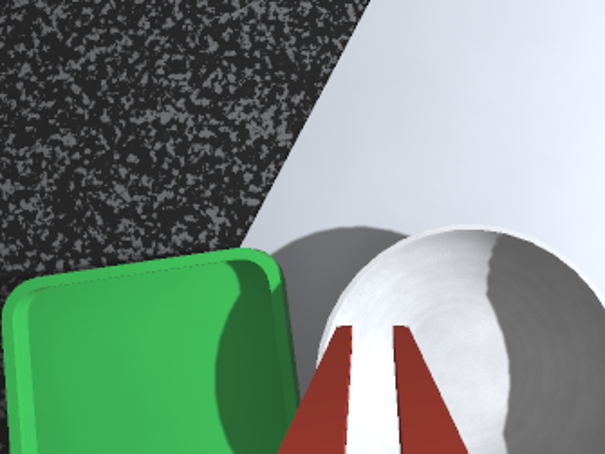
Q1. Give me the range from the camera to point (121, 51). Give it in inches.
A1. 15.4 inches

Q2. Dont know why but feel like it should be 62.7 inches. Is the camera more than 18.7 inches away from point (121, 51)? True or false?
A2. False

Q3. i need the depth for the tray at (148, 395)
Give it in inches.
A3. 14.7 inches

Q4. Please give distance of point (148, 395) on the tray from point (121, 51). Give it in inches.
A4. 9 inches

